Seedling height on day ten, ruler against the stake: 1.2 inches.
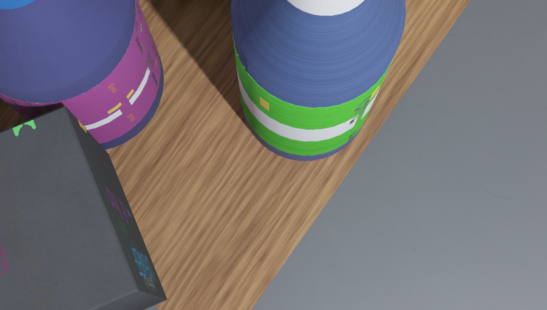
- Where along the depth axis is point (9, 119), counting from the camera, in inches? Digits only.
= 17.4
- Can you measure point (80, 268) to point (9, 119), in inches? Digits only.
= 5.1
